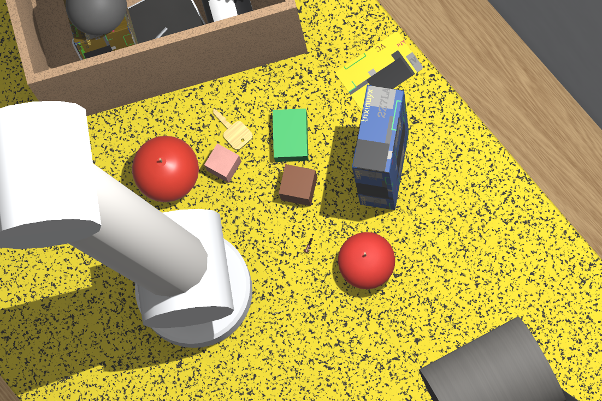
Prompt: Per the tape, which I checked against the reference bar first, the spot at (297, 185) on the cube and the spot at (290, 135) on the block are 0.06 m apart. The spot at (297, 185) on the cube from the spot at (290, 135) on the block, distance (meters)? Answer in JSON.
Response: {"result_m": 0.06}

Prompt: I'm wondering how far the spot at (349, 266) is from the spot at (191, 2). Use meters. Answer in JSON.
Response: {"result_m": 0.36}

